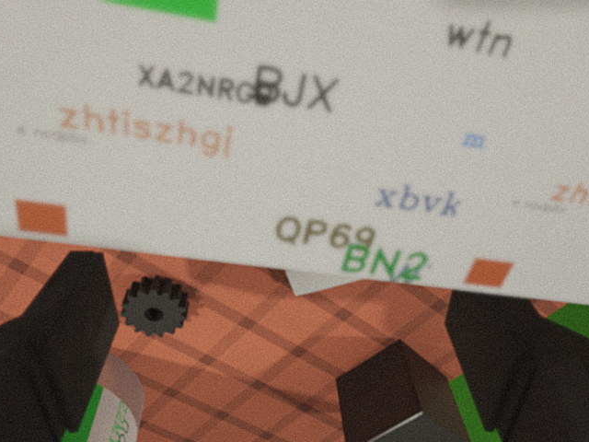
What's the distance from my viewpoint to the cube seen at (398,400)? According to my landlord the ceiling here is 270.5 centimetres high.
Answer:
17.5 centimetres.
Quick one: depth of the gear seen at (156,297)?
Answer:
16.4 centimetres.
